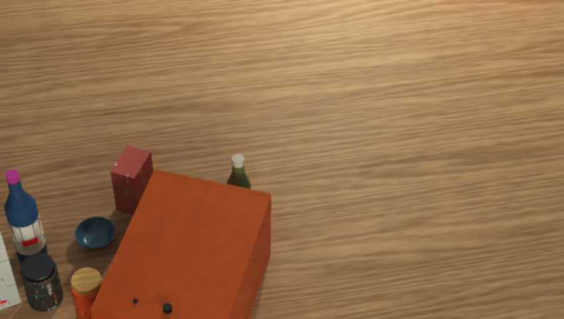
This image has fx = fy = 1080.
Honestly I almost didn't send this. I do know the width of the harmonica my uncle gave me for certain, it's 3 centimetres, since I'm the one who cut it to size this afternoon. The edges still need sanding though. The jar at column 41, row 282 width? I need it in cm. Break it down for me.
Depth ≈ 254.1 cm
Opposite edges: (24, 286), (59, 277)
Span in pixels = √((59 - 24)² + (286 - 277)²) = 36 px
Physical span = depth × span in pixels / focal length = 254.1 × 36 / 1080 = 8.5 cm
